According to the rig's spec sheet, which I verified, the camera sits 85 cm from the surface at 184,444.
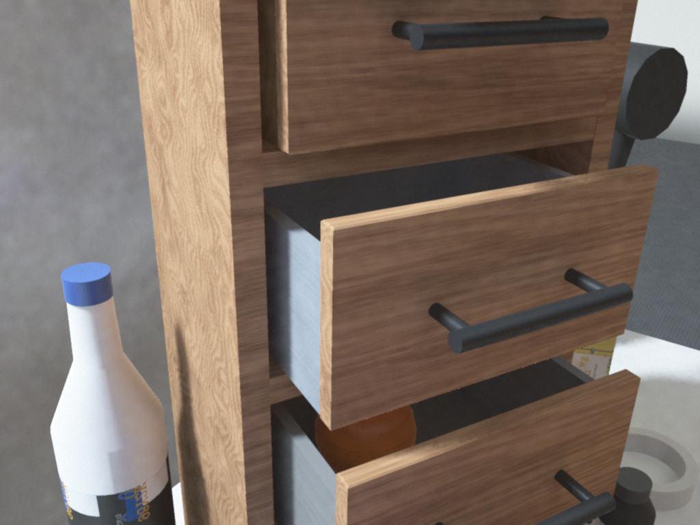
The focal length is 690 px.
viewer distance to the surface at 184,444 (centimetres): 85
